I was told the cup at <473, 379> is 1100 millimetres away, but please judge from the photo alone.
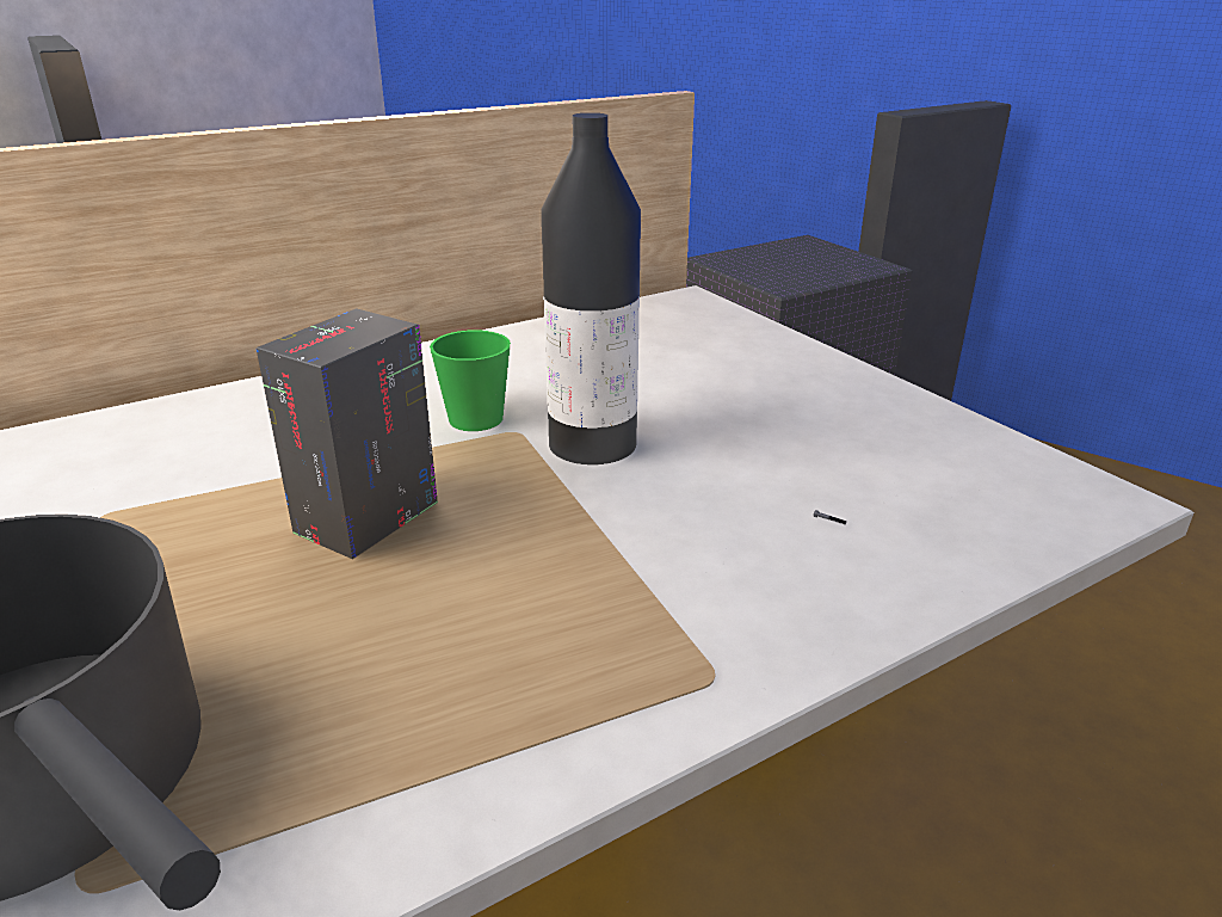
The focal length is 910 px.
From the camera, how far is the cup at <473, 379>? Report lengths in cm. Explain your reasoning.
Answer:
True size ≈ 6.7 cm
Edges: (438, 380), (506, 380)
Size in pixels = 506 - 438 = 68 px
Depth = focal length × true size / size in pixels = 910 × 6.7 / 68 = 89.7 cm
